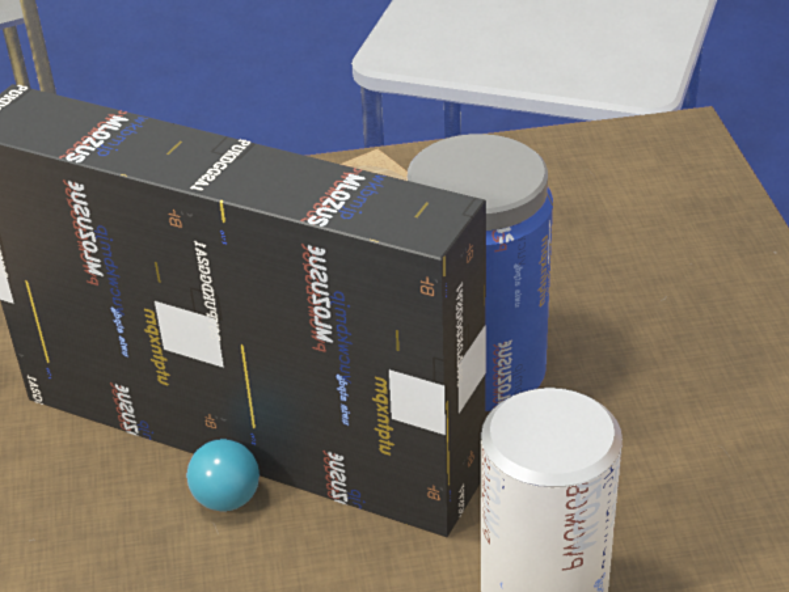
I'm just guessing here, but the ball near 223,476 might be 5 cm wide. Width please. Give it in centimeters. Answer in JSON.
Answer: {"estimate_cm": 3.8}
